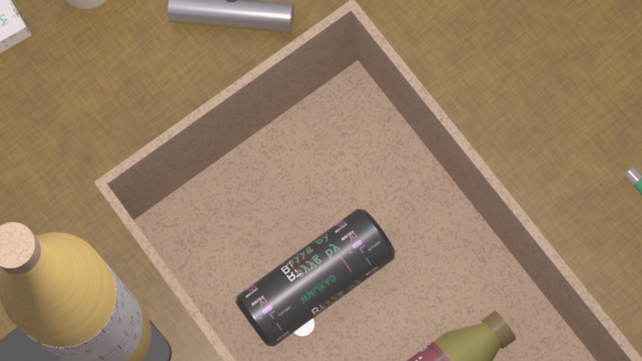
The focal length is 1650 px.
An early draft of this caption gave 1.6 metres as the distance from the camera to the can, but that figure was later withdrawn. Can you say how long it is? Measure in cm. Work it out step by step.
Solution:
Distance ≈ 136.8 cm
Opposite edges: (250, 324), (381, 229)
Apparent size = √((381 − 250)² + (324 − 229)²) = 162 px
Actual size = distance × apparent size ÷ focal length = 136.8 × 162 ÷ 1650 = 13.4 cm
